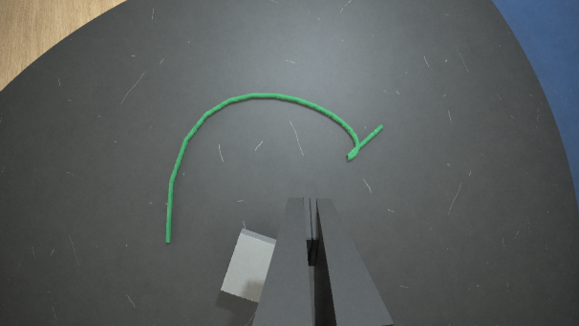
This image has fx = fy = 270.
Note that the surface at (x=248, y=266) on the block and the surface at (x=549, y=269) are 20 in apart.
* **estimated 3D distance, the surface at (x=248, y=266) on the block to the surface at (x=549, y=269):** 20 in
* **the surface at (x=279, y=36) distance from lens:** 10.4 in
